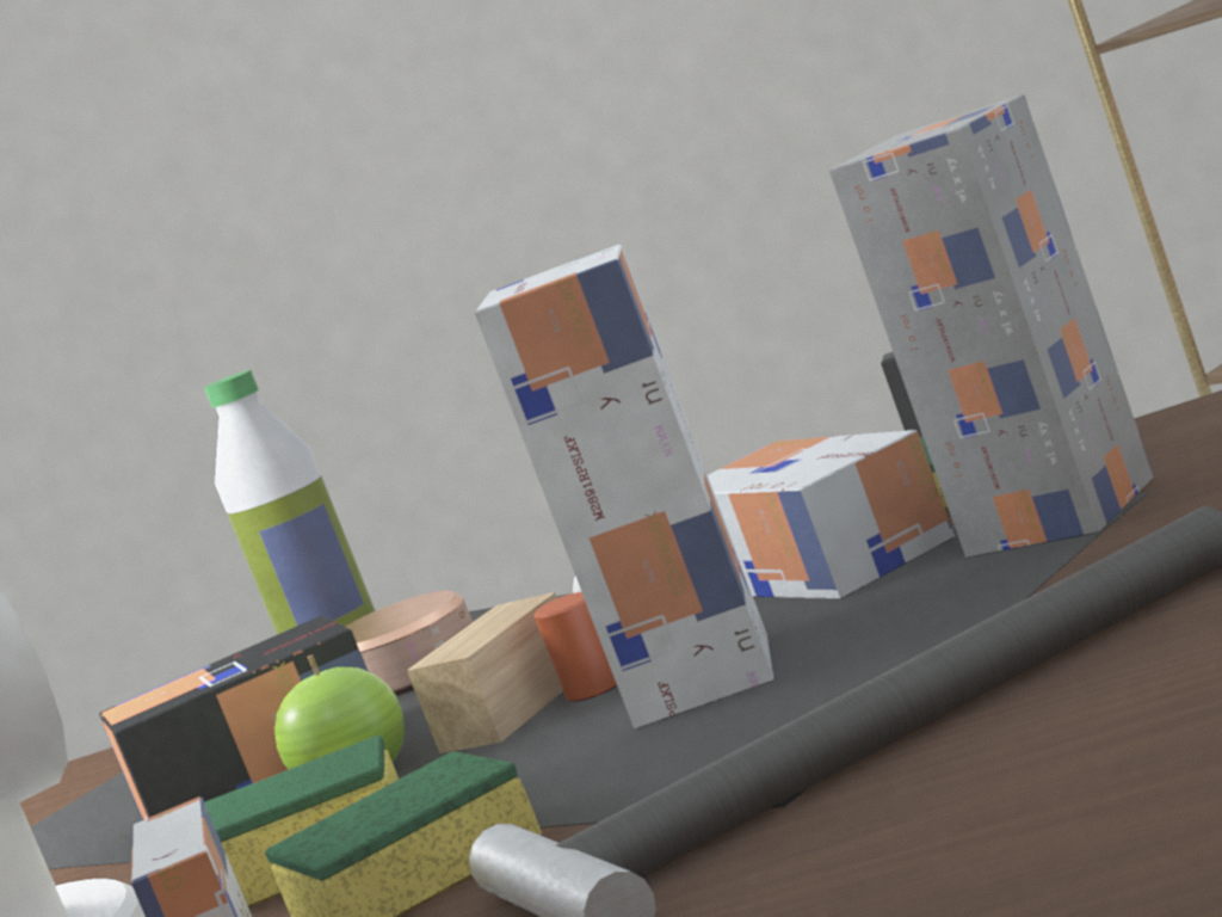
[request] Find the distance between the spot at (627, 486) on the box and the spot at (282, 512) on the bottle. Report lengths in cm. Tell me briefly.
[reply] roughly 41.1 centimeters
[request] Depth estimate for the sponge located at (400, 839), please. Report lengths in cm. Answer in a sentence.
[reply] It's roughly 90.3 centimeters from the lens.
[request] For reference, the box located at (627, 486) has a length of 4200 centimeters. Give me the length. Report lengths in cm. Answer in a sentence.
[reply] It looks closer to 20.6 centimeters, so I'd double-check that 4200 centimeters.
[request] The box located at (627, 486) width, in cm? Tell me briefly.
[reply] 7 centimeters or so.
